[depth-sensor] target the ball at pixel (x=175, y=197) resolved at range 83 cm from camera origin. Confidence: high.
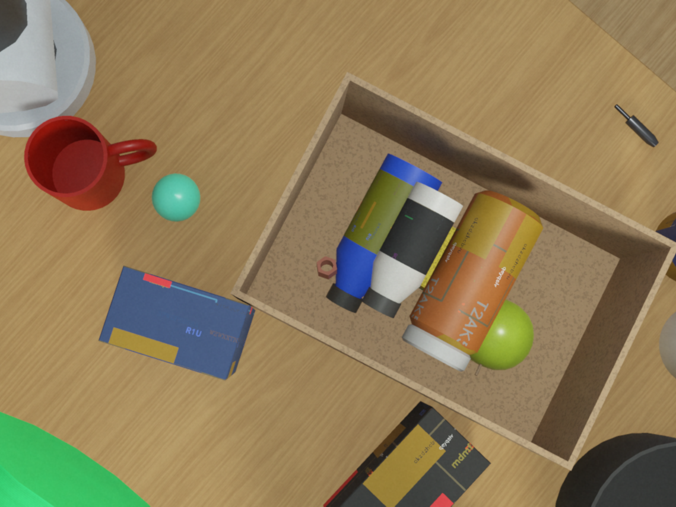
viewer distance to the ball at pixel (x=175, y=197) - 83 cm
